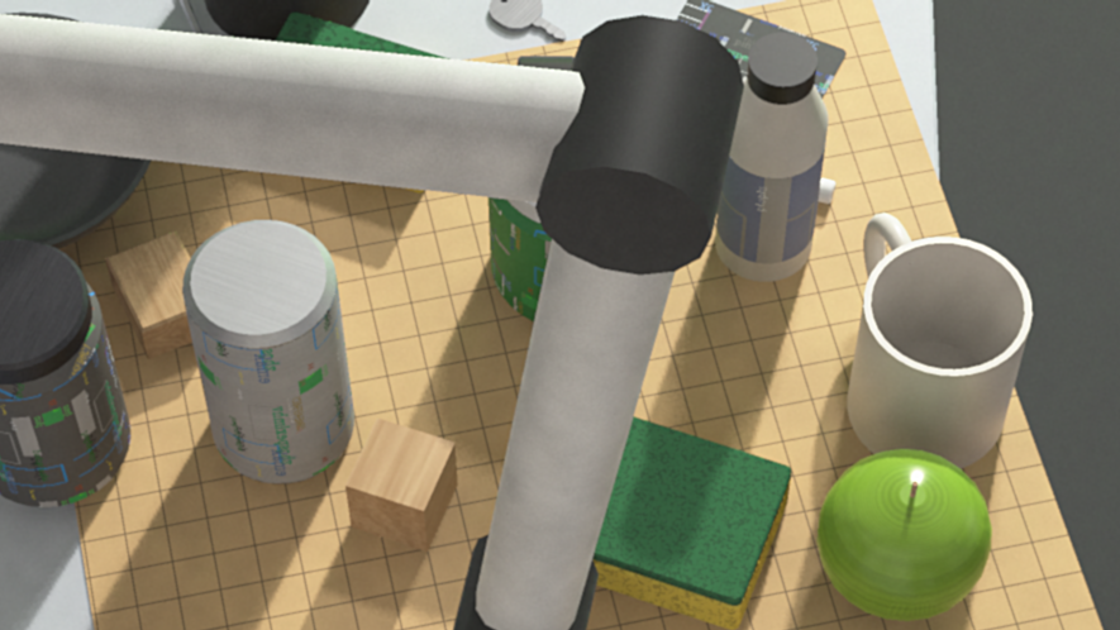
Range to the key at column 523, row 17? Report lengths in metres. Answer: 1.395 m
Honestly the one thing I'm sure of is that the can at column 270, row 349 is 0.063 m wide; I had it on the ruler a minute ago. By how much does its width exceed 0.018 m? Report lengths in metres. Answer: 0.045 m
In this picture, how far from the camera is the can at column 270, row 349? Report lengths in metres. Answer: 1.16 m
